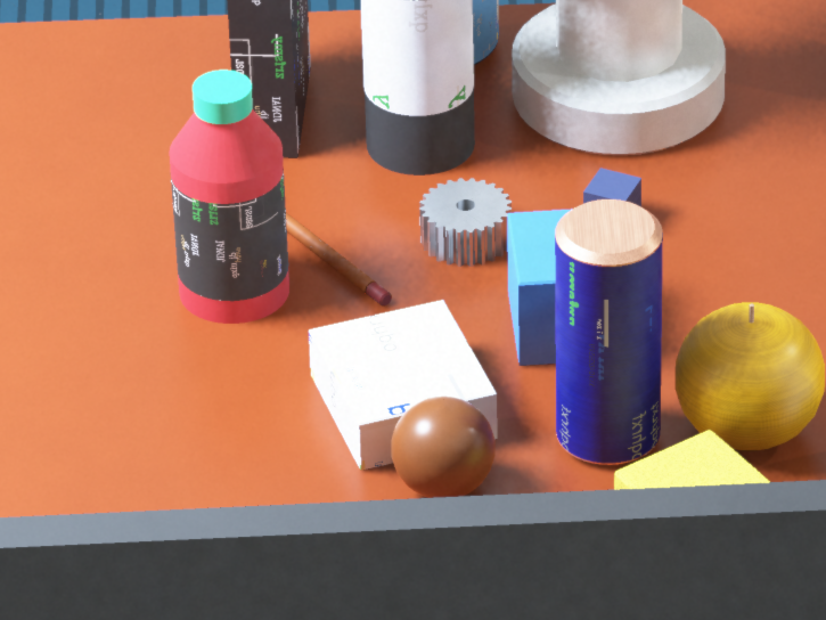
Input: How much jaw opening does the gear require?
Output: ~5 cm
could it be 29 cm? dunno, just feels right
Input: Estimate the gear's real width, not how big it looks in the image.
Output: ~5 cm
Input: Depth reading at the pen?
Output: ~241 cm
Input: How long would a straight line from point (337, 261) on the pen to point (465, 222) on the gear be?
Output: ~7 cm
